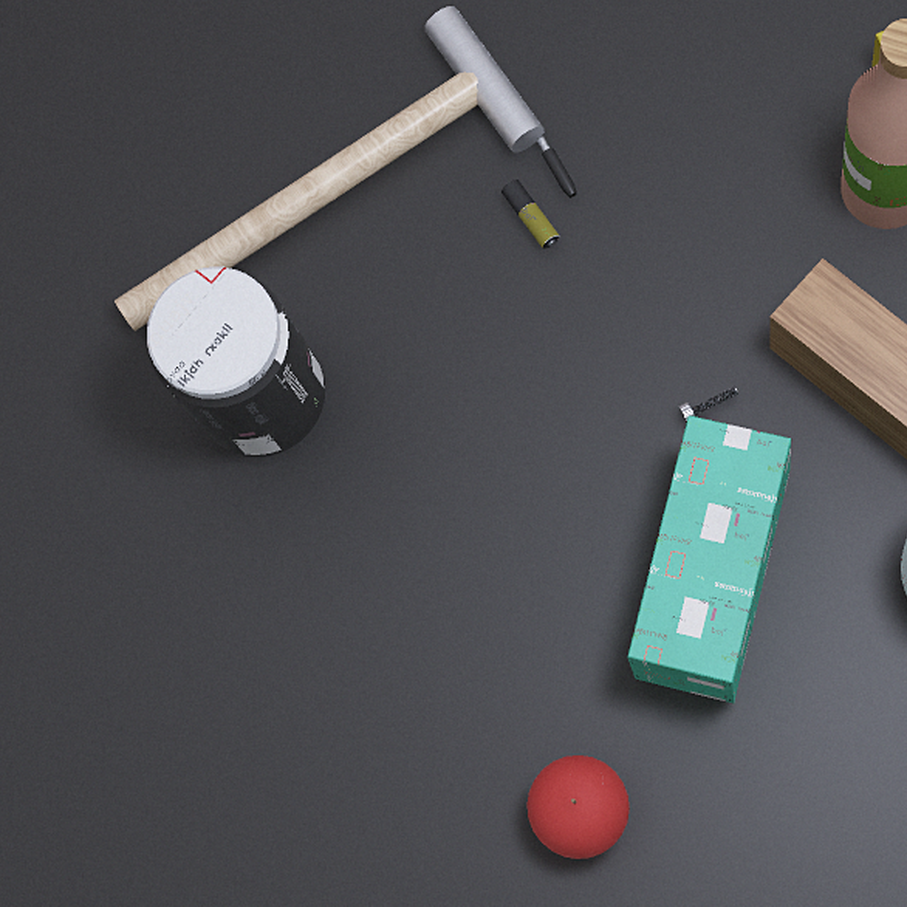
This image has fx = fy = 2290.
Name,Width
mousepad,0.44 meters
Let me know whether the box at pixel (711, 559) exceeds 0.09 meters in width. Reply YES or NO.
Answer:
NO
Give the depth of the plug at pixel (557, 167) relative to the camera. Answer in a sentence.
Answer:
Relative to the camera, the plug at pixel (557, 167) sits at a depth of 1.55 meters.
